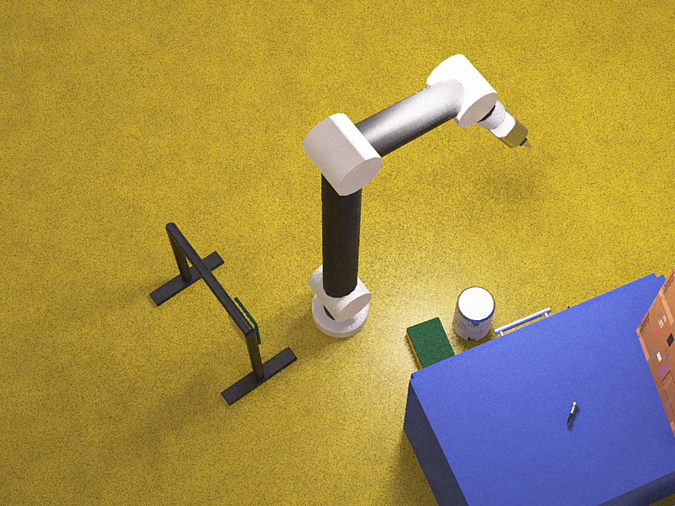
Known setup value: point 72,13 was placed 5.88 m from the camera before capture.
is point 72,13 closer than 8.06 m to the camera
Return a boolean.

True

